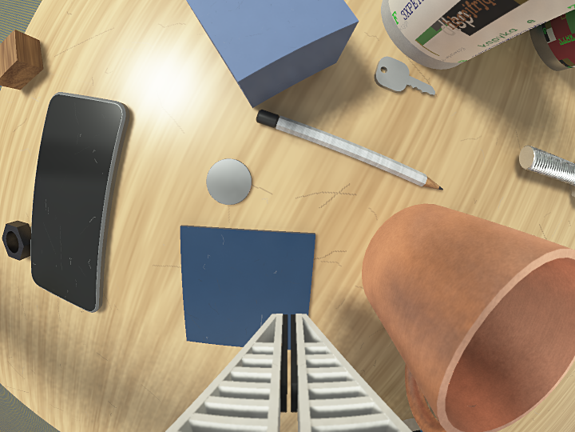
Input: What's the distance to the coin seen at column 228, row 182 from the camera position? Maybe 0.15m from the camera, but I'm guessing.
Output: approx. 0.161m
